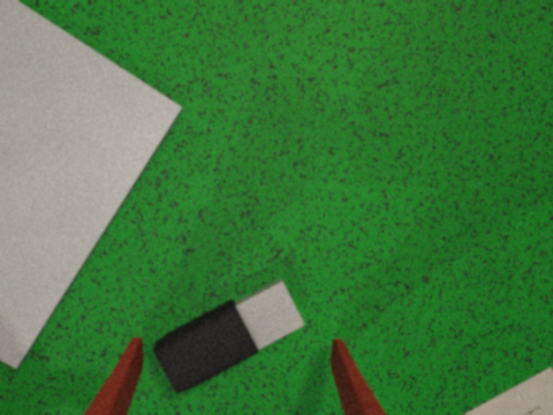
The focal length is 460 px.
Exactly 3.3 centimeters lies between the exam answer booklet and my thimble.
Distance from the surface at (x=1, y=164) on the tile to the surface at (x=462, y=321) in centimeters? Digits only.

16.2

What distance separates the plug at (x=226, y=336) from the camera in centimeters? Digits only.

14.2

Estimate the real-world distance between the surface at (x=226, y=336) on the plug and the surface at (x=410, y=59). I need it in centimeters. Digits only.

11

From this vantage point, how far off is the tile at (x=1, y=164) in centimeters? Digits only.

13.7

